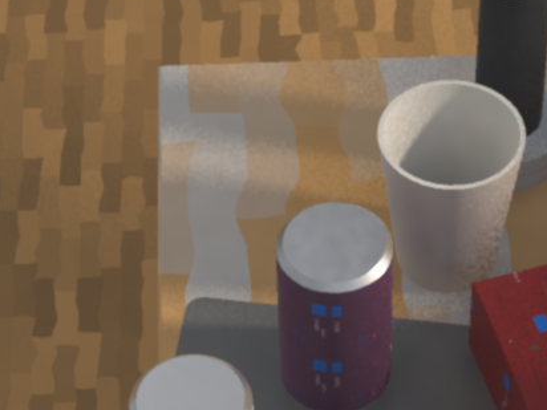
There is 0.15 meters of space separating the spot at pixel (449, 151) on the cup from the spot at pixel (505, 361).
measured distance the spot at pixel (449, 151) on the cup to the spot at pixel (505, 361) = 0.15 meters
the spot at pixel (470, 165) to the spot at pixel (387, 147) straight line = 0.07 meters
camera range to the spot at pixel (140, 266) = 2.29 meters
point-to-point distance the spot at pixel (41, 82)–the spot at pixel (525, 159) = 1.05 meters
